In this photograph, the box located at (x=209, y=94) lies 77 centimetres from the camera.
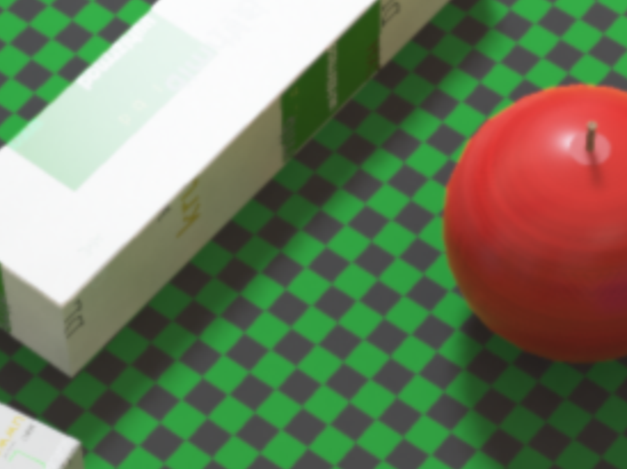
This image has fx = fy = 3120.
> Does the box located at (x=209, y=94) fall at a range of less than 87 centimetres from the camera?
Yep
